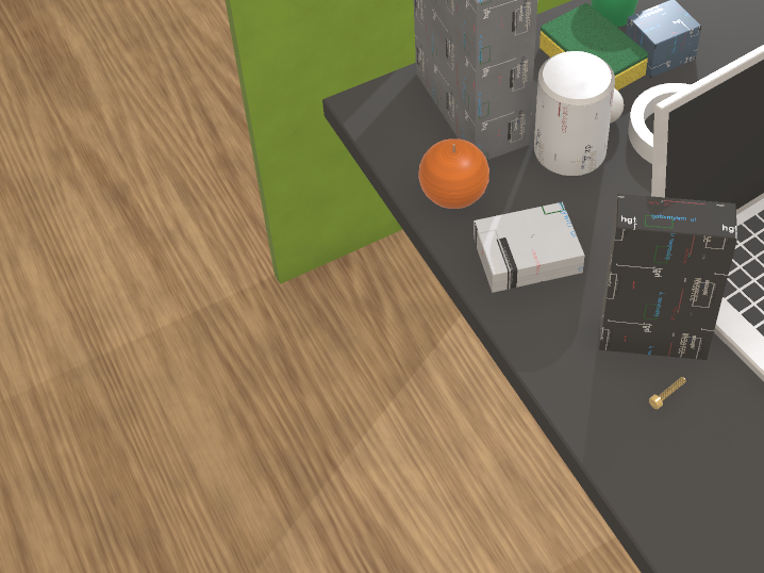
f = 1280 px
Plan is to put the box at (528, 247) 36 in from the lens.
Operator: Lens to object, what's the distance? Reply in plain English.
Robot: Depth: 46.9 in.
